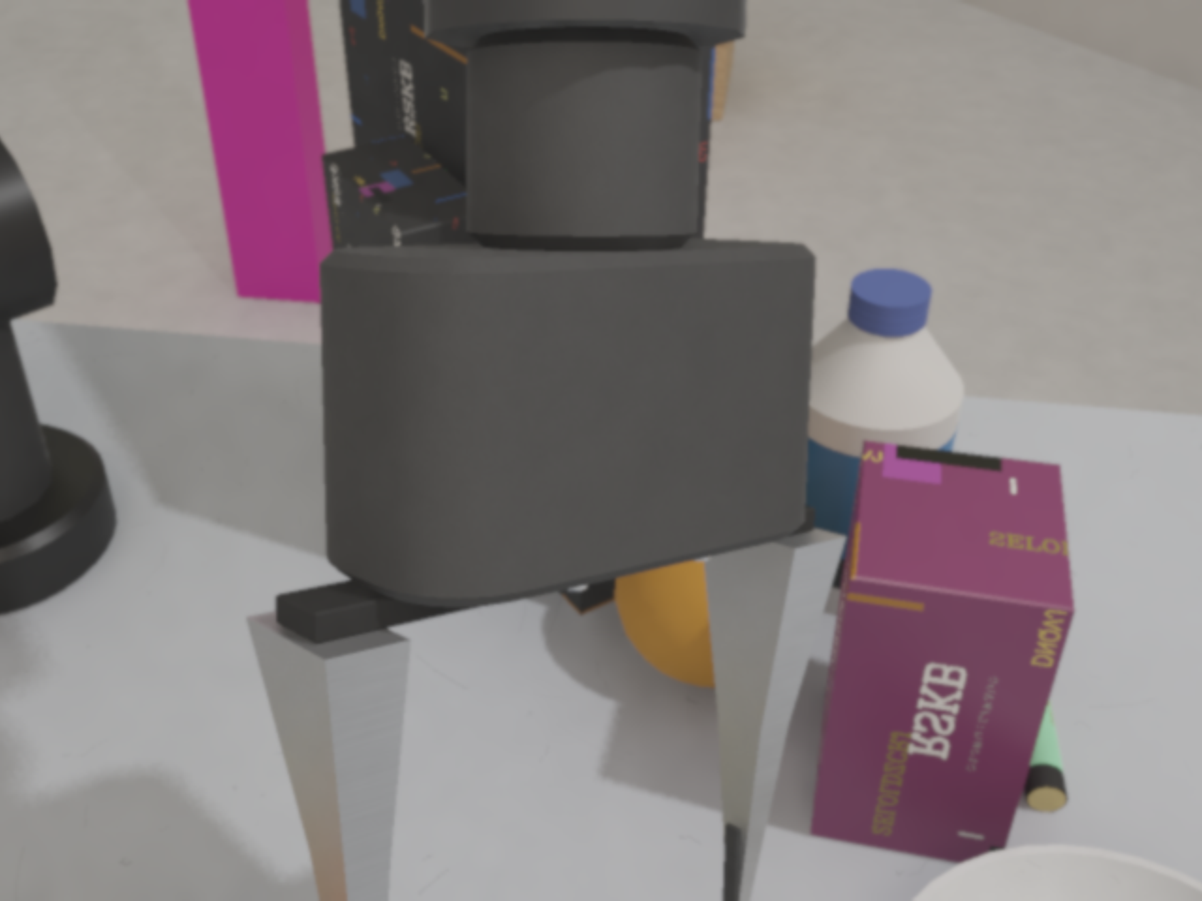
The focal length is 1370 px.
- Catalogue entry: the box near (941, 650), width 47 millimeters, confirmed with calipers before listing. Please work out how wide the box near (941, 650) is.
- 47 millimeters
